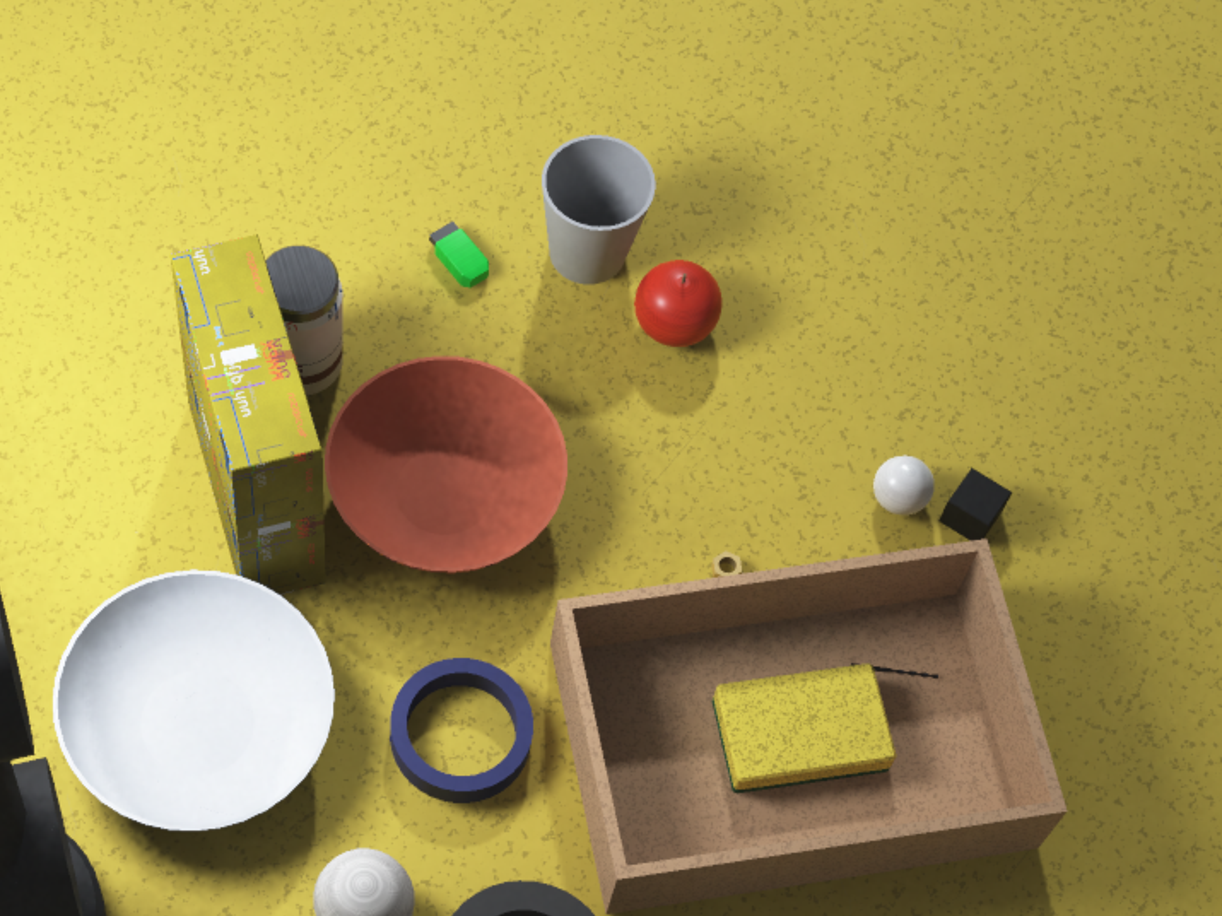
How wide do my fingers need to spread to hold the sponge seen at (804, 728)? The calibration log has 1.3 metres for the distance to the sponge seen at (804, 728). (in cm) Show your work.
Distance from the camera = 130.0 cm (given)
Opposite edges: (796, 673), (811, 781)
Apparent size = sqrt((811 - 796)^2 + (781 - 673)^2) = 109 px
Focal length ≈ 2460 px
Real size = distance from the camera * apparent size / focal length = 130.0 * 109 / 2460 = 5.8 cm
